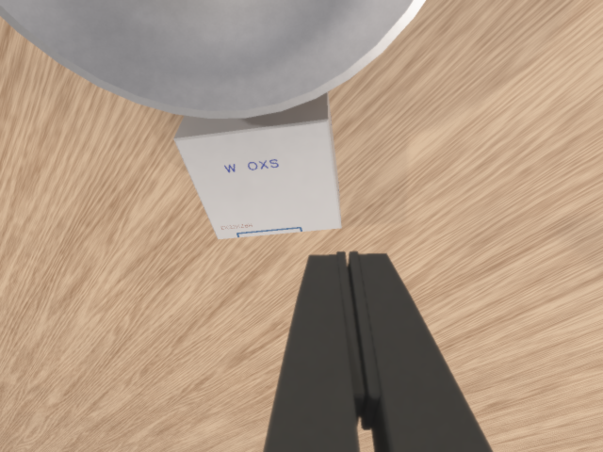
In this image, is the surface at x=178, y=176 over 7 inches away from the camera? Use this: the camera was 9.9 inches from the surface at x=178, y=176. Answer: yes
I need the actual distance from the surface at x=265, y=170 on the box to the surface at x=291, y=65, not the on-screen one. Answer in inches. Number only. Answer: 2.1
